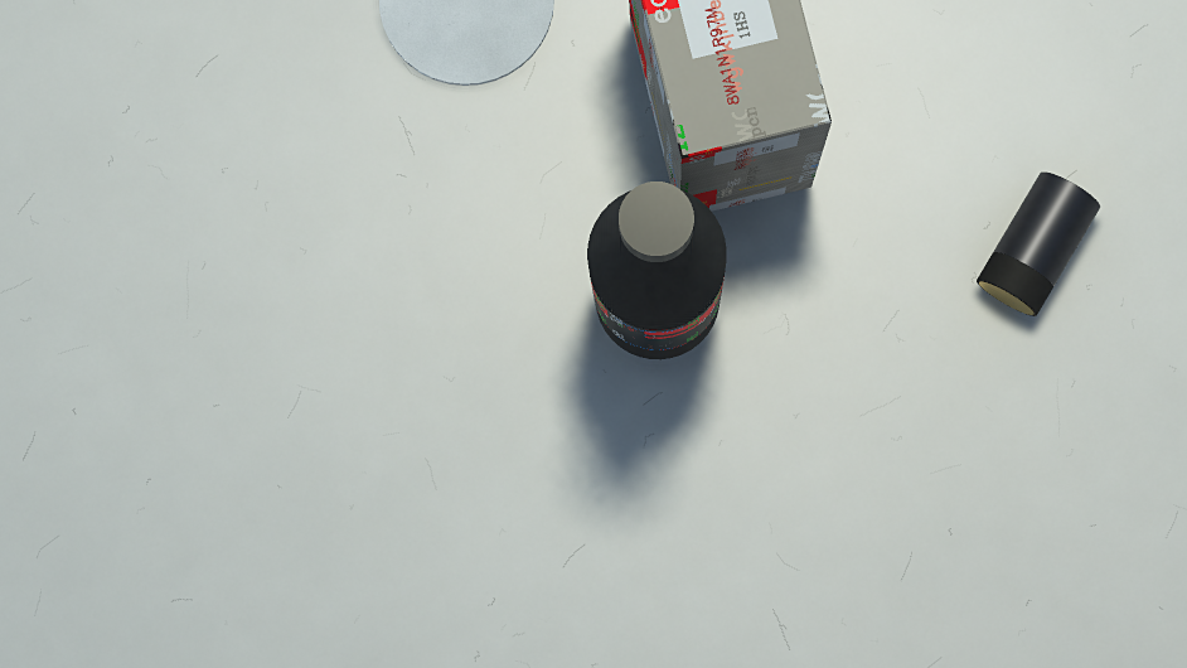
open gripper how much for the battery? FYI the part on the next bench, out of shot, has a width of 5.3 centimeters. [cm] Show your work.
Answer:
Distance from the camera ≈ 125.6 cm
Edges: (1008, 225), (1068, 260)
Size in pixels = √((1068 − 1008)² + (260 − 225)²) = 69 px
Focal length ≈ 2670 px
Real size = distance from the camera × size in pixels / focal length = 125.6 × 69 / 2670 = 3.2 cm
